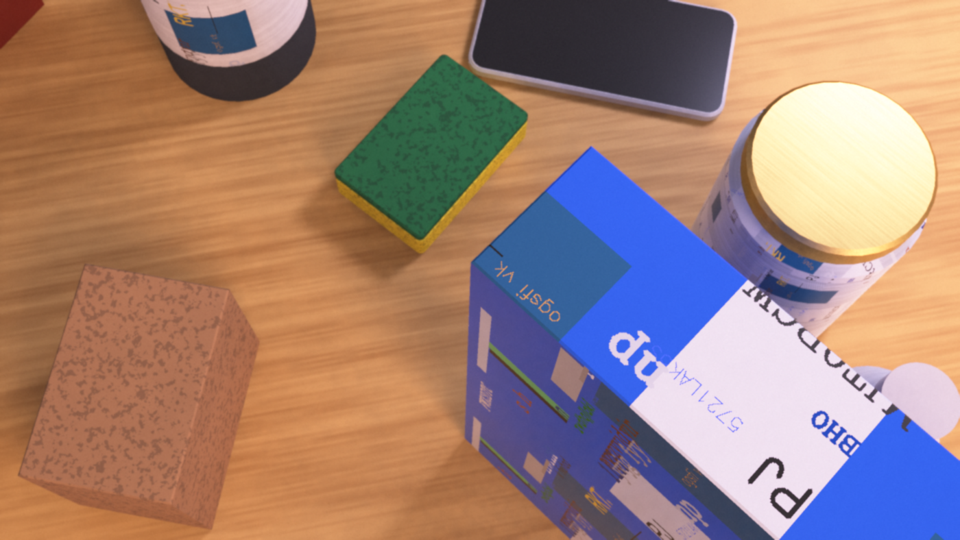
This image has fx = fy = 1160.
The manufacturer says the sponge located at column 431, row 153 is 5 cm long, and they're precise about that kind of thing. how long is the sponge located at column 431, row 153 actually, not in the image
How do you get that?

Physical size = 5.0 cm (from the question)
There's nothing to calculate: the length is 5.0 cm.
